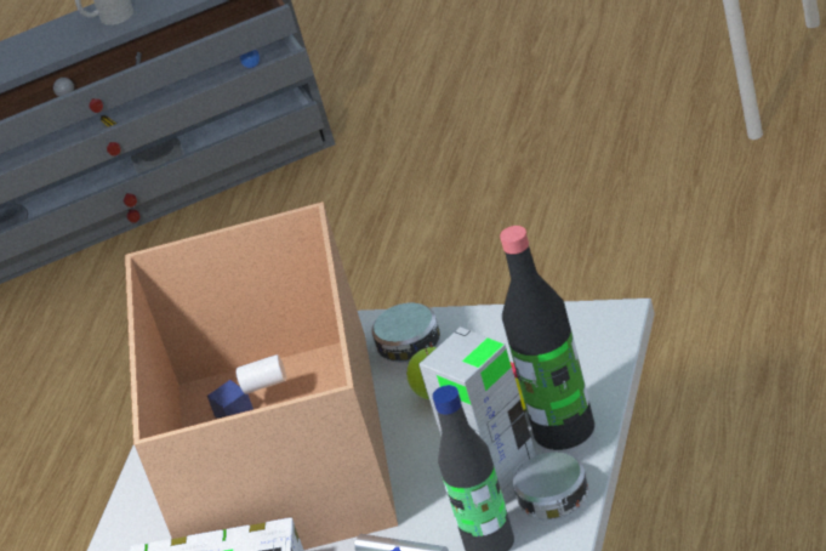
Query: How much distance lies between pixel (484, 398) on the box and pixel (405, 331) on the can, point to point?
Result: Approximately 1.1 ft.
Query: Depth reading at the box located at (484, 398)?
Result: Approximately 9.3 ft.
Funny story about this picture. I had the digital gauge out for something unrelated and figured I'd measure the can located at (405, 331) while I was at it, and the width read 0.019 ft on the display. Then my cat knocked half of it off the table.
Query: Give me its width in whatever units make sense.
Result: 0.019 ft can't be right. It looks like about 0.3 ft.
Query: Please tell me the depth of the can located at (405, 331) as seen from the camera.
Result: Approximately 10.4 ft.
